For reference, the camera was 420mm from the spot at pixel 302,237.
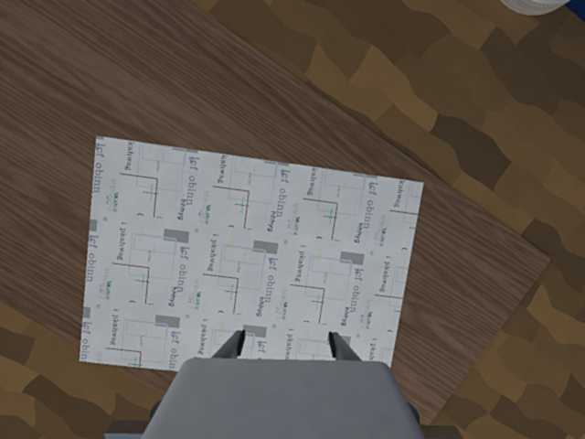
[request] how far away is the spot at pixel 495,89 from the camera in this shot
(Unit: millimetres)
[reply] 414
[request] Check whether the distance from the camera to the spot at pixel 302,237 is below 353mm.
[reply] nope
